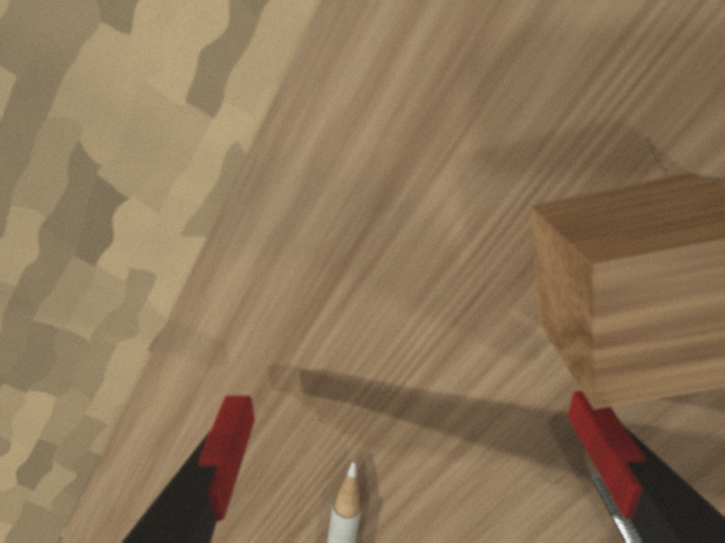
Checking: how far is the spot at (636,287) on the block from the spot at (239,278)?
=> Approximately 96 millimetres.
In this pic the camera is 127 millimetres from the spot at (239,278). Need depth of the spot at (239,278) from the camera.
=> The depth is 127 millimetres.
